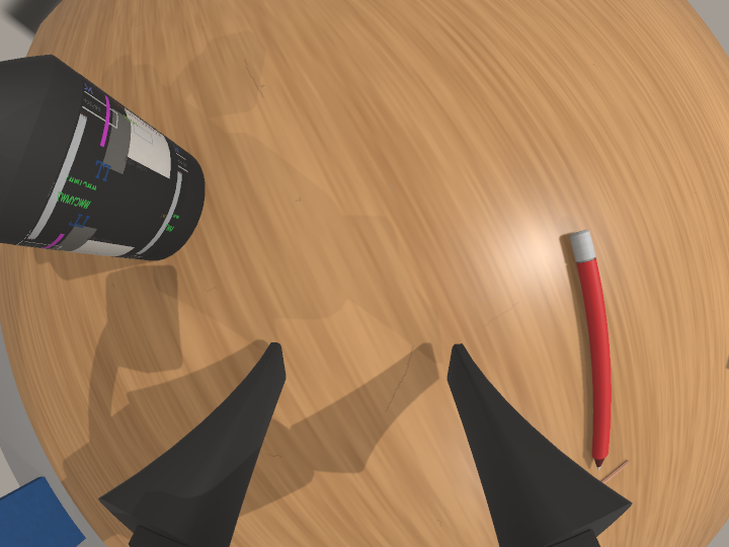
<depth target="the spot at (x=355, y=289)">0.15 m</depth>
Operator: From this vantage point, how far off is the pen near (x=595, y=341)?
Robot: 0.136 m
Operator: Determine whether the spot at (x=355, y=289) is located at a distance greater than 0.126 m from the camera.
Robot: yep
